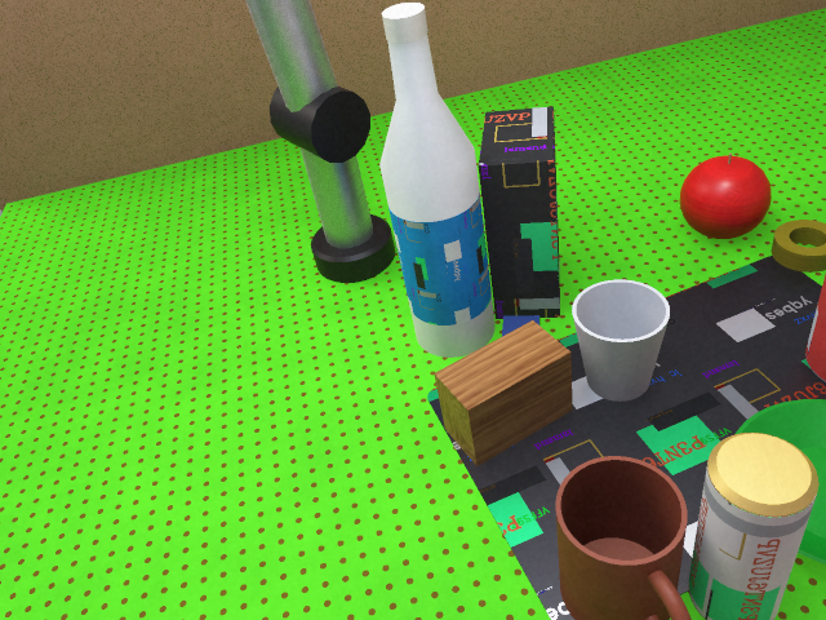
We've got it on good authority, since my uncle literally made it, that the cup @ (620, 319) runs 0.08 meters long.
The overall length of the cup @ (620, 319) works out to 0.08 meters.
